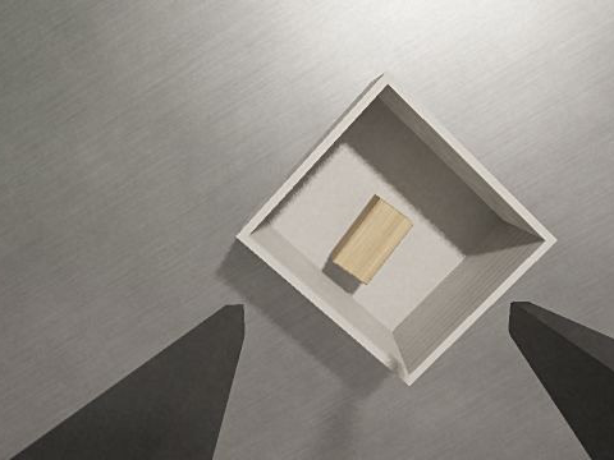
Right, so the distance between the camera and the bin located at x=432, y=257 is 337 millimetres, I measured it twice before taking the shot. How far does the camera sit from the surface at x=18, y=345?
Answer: About 354 millimetres
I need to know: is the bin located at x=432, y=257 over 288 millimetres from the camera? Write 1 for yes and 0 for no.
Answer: 1
